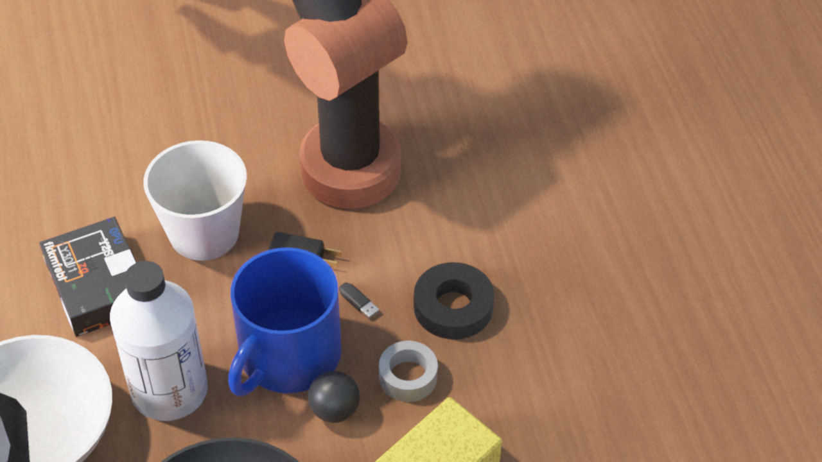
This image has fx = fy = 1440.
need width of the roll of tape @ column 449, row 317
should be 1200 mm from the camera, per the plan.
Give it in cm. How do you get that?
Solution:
Distance ~ 125.9 cm
Opposite edges: (413, 300), (493, 300)
Apparent size = 493 - 413 = 80 px
Physical size = distance * apparent size / focal length = 125.9 * 80 / 1440 = 7.0 cm
